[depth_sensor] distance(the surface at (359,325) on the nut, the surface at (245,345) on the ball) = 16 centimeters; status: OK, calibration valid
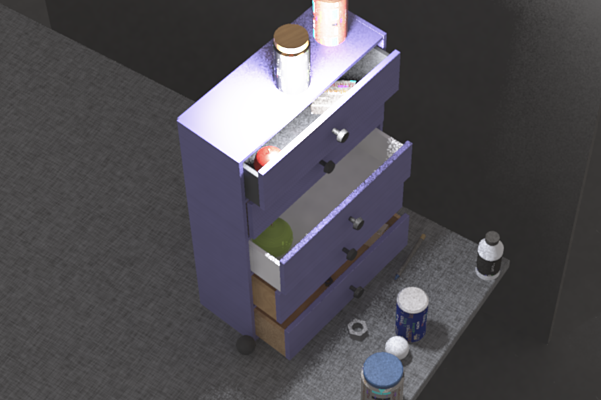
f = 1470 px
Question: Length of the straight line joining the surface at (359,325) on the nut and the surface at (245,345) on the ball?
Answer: 16 centimeters

